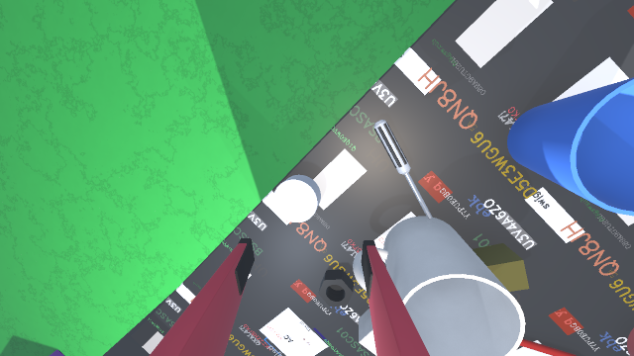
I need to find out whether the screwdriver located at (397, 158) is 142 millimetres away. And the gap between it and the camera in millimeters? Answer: About 245 millimetres.
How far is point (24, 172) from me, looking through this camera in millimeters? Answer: About 1320 millimetres.
